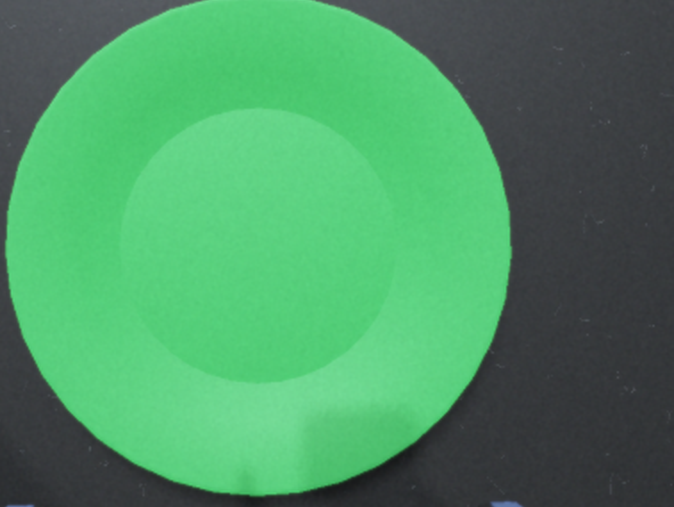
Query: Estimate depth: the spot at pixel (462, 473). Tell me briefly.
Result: The spot at pixel (462, 473) sits about 459 millimetres away.
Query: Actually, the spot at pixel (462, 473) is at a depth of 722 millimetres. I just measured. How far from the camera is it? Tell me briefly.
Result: No need to estimate: it's 722 millimetres.
